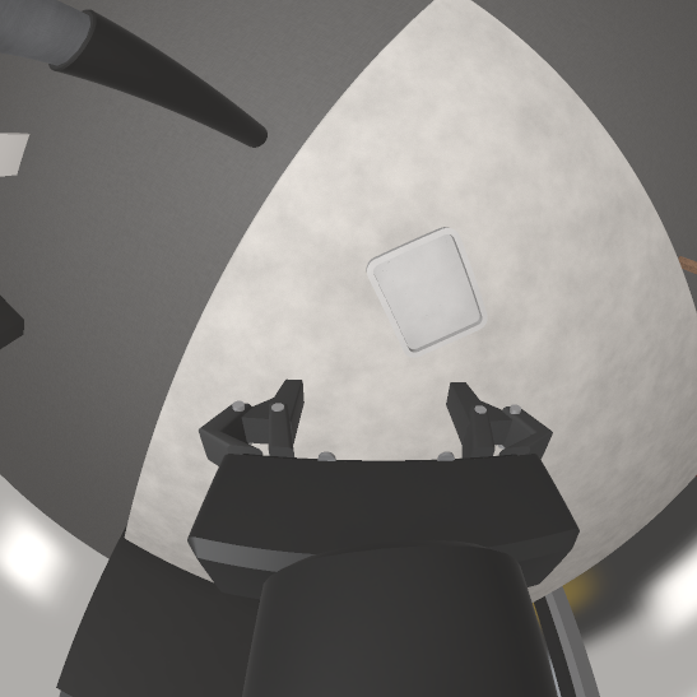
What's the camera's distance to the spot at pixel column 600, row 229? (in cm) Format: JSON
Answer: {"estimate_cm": 27.1}
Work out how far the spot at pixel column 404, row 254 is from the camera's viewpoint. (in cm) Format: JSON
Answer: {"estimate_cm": 29.2}
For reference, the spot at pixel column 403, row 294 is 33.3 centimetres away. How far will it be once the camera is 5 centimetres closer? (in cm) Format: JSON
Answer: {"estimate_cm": 28.3}
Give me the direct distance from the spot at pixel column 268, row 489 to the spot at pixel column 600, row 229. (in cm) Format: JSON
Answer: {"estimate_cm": 43.6}
